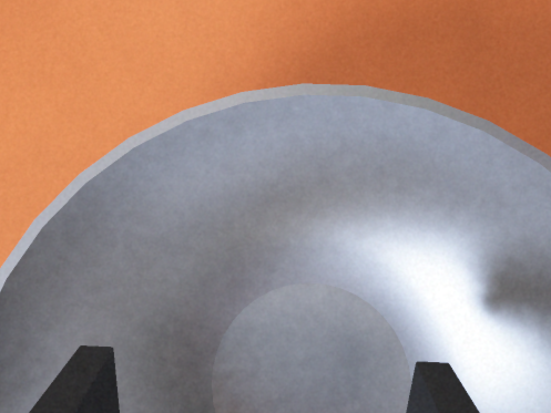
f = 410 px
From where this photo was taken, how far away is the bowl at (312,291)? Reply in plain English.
Relative to the camera, the bowl at (312,291) sits at a depth of 15.7 cm.
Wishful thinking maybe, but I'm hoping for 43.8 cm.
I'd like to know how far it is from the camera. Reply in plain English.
The distance from the camera to the bowl at (312,291) is 15.7 cm.
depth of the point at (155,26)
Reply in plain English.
The distance between the lens and the point at (155,26) is 17.7 cm.
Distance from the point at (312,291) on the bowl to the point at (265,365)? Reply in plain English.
Straight-line distance, the point at (312,291) on the bowl to the point at (265,365): 3.2 cm.
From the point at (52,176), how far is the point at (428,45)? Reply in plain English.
The direct distance between the point at (52,176) and the point at (428,45) works out to 16.5 cm.
